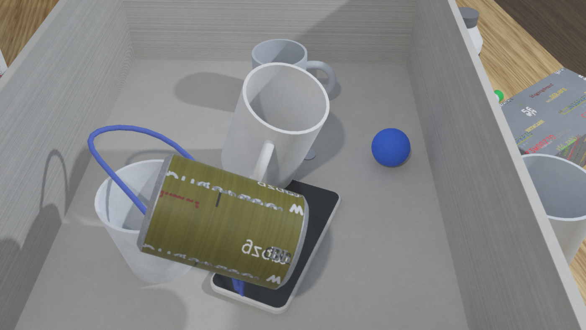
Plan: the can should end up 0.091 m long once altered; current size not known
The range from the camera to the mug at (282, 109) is 0.578 m.
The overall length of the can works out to 0.109 m.
